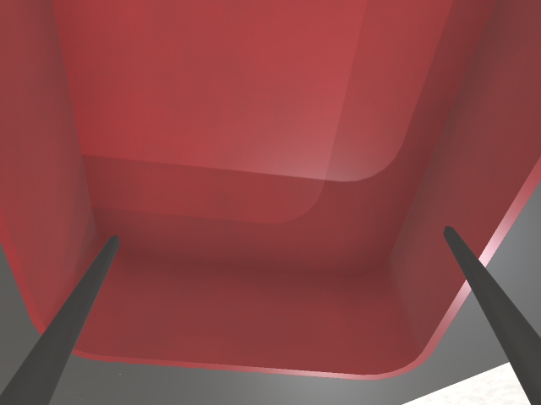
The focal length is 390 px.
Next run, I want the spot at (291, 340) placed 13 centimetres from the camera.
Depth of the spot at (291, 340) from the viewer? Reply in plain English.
The scene depth at the spot at (291, 340) is 23.8 centimetres.
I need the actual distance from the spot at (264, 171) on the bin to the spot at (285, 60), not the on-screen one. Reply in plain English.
Measured point to point, the spot at (264, 171) on the bin and the spot at (285, 60) are 6.5 centimetres apart.
